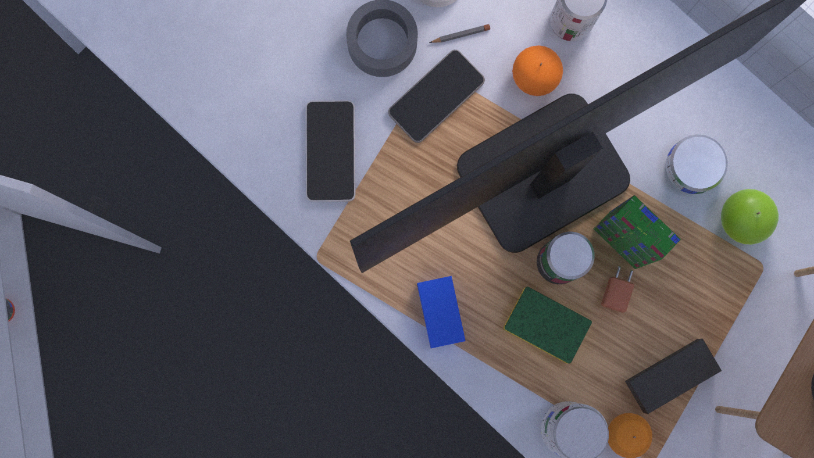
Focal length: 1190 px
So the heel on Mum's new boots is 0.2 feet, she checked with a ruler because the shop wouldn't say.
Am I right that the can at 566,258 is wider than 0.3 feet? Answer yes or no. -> No
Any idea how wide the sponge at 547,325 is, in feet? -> 0.2
